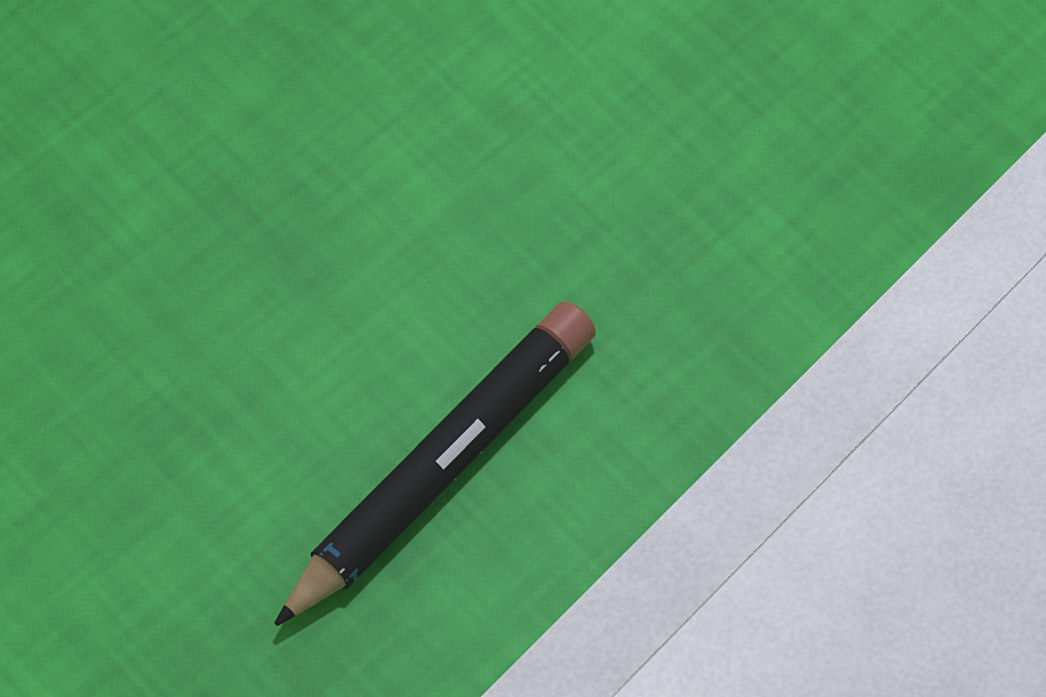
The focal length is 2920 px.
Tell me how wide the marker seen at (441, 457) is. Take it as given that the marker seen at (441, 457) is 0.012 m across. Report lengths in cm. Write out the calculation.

Real span ≈ 1.2 cm, as given
Answer: 1.2 cm
